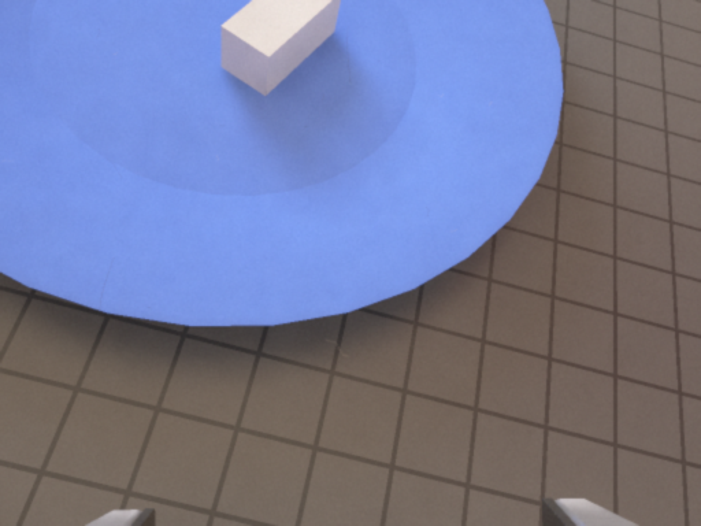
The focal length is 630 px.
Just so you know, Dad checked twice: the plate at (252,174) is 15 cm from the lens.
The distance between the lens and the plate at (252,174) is 15 cm.
